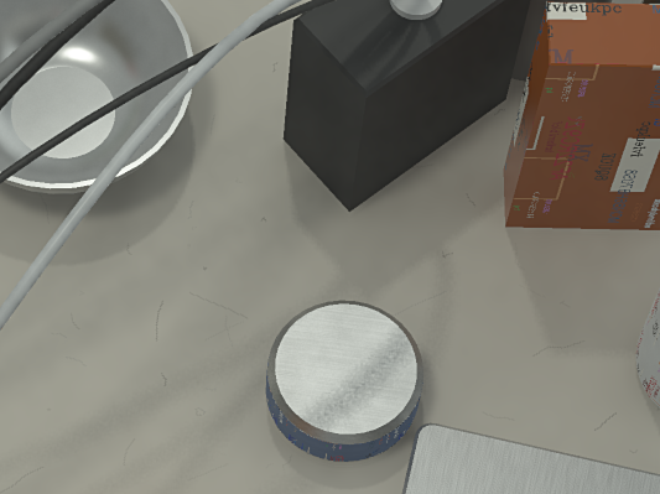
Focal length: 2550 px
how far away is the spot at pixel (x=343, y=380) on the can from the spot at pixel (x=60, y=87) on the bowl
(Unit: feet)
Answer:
0.8 feet
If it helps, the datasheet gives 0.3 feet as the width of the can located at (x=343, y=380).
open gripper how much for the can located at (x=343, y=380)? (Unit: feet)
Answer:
0.3 feet
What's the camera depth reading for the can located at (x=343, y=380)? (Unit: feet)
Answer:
4.9 feet
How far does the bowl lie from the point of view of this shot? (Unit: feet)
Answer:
5.3 feet
